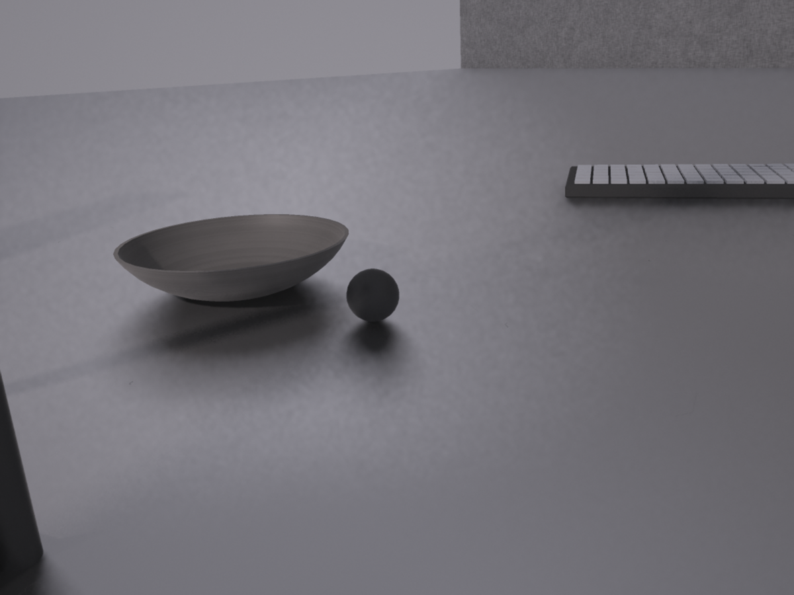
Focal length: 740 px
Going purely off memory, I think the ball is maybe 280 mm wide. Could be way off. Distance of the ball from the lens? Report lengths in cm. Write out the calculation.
Physical size ≈ 3.2 cm
Opposite edges: (354, 313), (391, 276)
Size in pixels = √((391 - 354)² + (313 - 276)²) = 52 px
Distance from the camera = focal length · physical size / size in pixels = 740 · 3.2 / 52 = 45.5 cm
